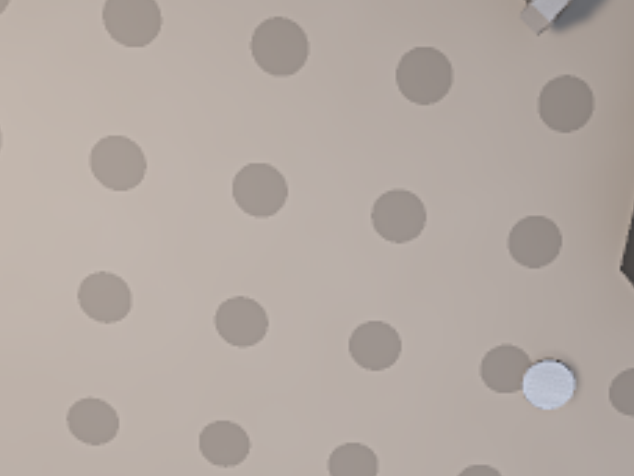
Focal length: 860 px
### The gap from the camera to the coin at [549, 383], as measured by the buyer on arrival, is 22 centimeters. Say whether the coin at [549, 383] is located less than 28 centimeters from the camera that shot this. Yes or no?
Yes

